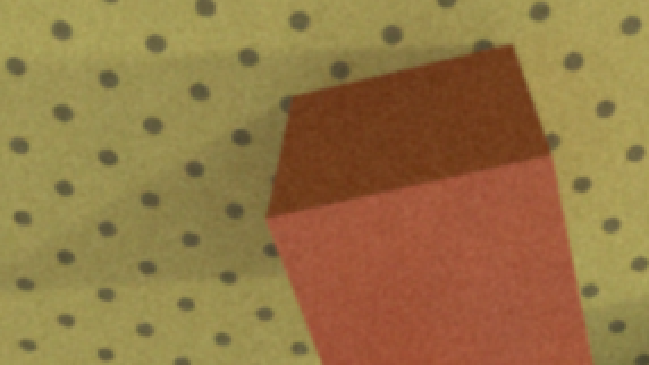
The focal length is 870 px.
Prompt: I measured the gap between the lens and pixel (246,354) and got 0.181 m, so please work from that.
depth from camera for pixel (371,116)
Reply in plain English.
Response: 0.134 m.

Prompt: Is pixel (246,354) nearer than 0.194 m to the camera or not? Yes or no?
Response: yes

